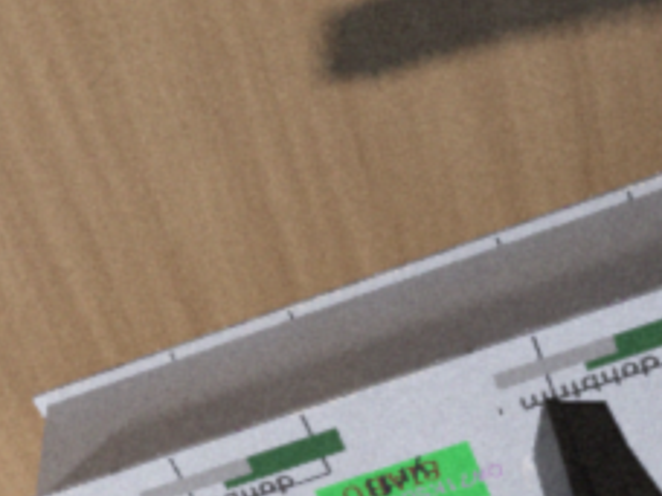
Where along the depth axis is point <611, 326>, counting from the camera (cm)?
The depth of point <611, 326> is 18.4 cm.
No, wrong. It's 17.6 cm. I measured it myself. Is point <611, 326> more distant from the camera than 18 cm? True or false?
false
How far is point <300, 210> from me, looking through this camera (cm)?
The depth of point <300, 210> is 19.1 cm.
